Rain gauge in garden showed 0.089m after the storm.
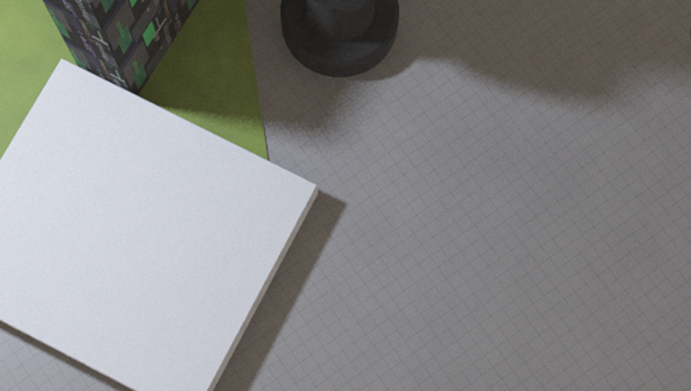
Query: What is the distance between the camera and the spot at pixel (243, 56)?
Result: I'd say 1.175m.
